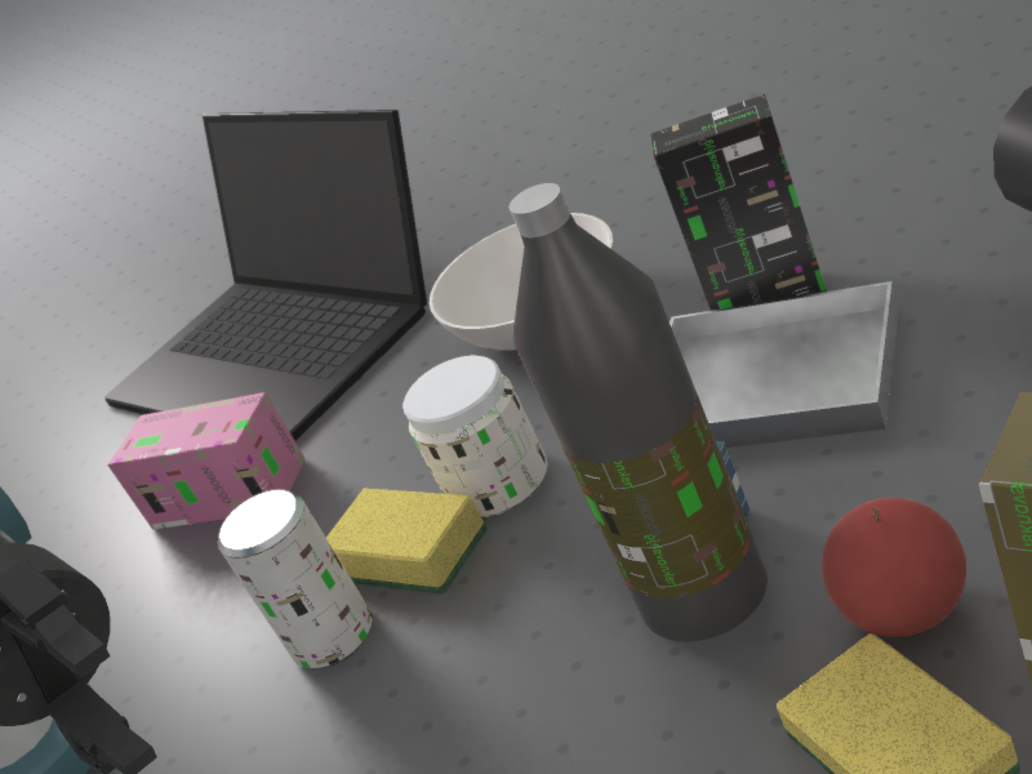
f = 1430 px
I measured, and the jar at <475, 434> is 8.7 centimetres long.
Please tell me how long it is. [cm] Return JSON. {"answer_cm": 8.7}
